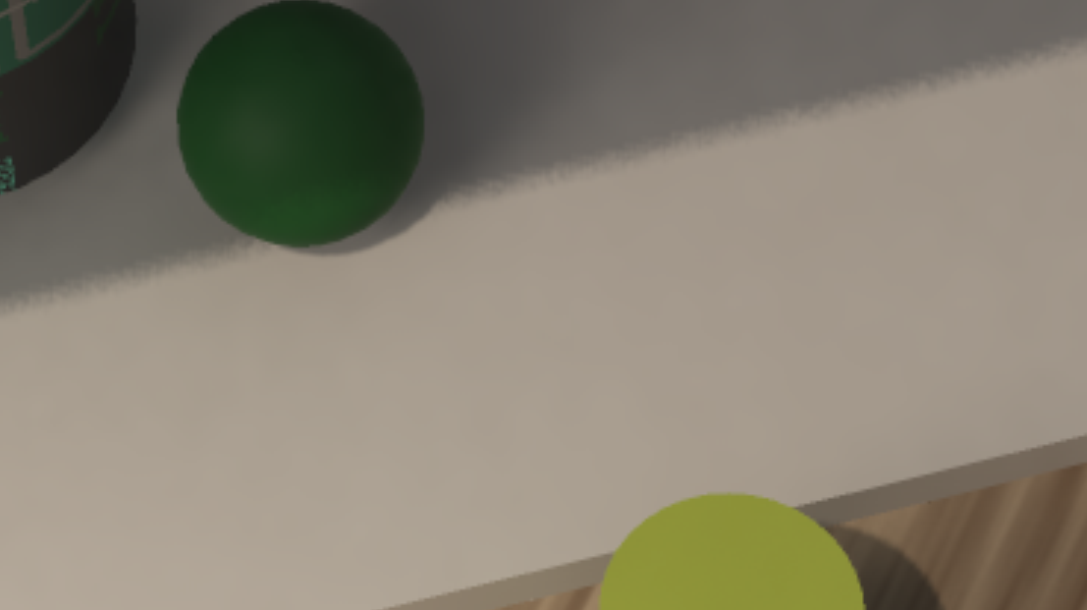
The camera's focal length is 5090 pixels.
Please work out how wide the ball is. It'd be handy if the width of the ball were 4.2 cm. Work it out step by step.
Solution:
Distance ≈ 80.9 cm
Endpoints: (178, 123), (422, 123)
Size in pixels = 422 - 178 = 244 px
Physical size = distance × size in pixels / focal length = 80.9 × 244 / 5090 = 3.9 cm
